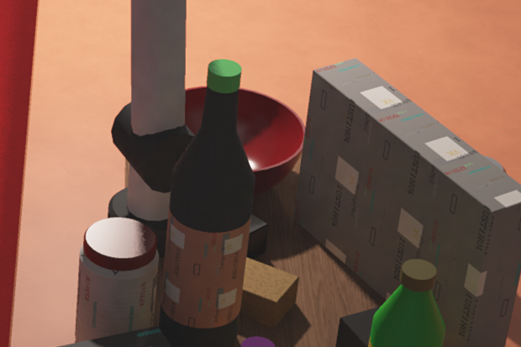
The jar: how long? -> 0.11 meters.
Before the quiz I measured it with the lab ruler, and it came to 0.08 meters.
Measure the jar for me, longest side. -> 0.08 meters.
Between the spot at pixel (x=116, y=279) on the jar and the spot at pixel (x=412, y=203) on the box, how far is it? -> 0.23 meters.
